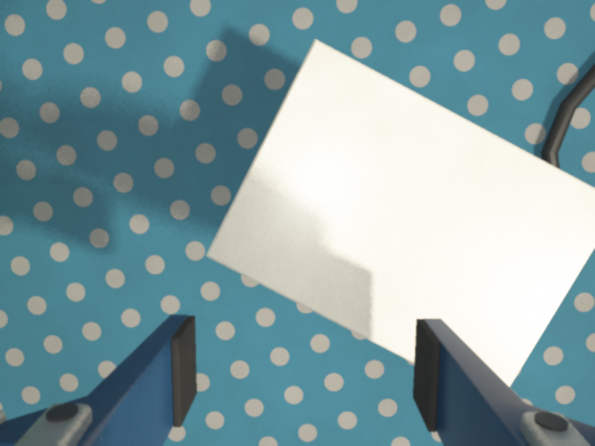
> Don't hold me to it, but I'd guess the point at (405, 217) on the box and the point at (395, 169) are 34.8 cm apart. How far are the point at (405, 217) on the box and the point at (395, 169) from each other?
1.6 cm
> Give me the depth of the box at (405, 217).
14.2 cm
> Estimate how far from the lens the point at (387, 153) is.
14 cm
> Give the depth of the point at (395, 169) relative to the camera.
14.1 cm
